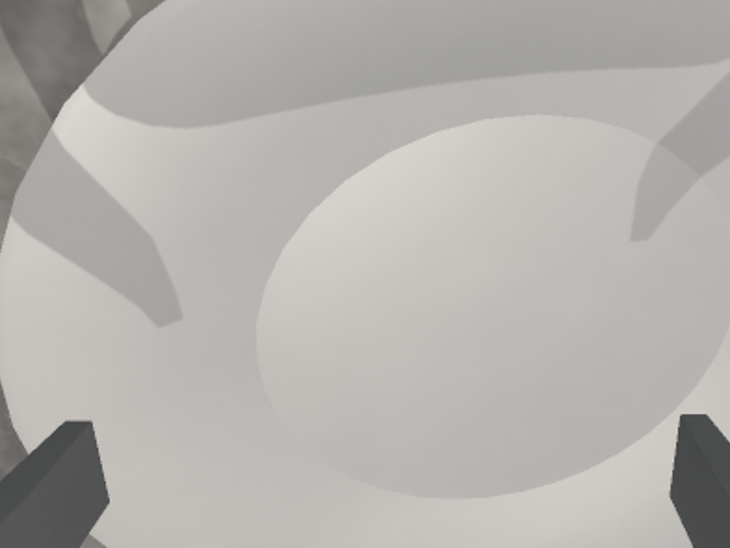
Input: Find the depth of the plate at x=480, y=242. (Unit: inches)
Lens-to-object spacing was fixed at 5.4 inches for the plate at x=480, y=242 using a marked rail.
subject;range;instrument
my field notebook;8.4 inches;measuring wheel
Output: 5.4 inches
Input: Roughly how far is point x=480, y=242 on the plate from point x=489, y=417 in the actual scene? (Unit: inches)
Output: 2.4 inches
